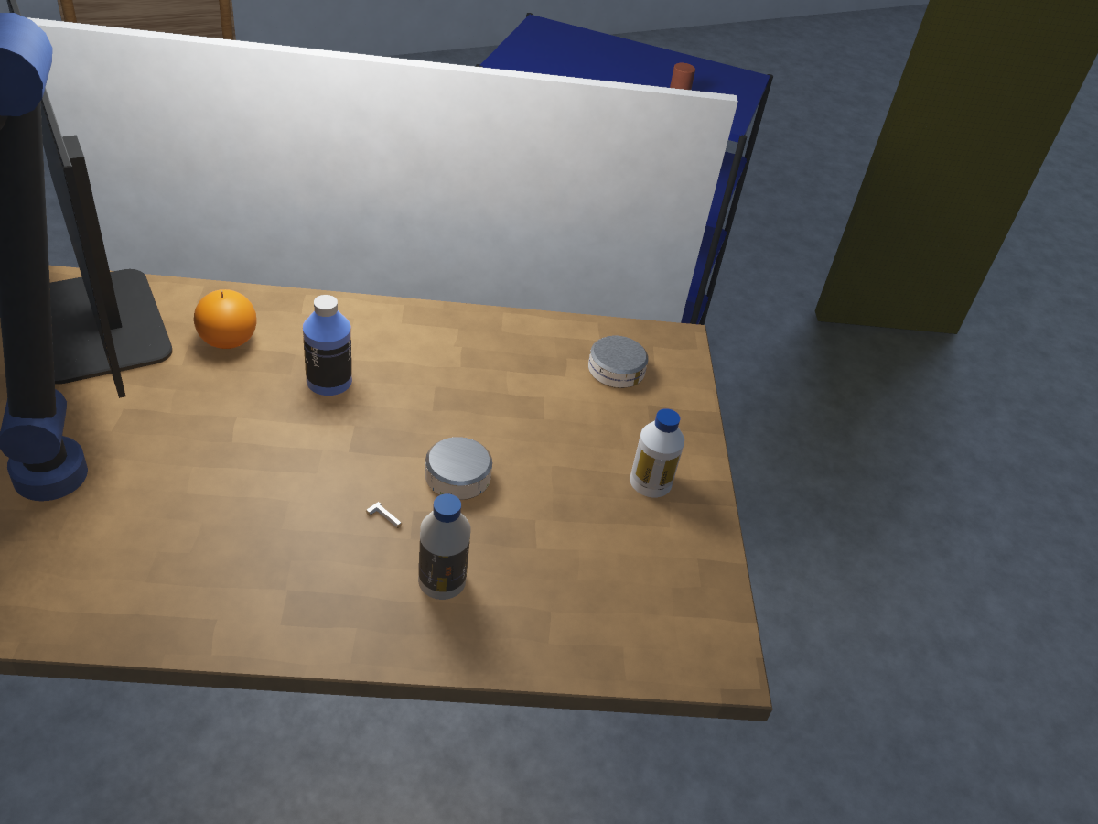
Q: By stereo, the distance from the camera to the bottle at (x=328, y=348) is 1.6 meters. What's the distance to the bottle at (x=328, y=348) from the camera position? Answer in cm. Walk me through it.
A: Depth = 160.0 cm (as stated)
No estimate is needed, so the answer is 160.0 cm.
